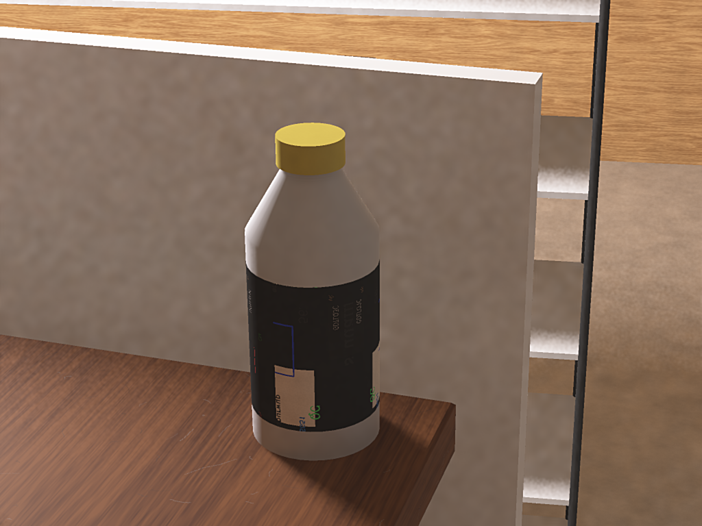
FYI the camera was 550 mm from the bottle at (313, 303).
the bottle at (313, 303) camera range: 550 mm.
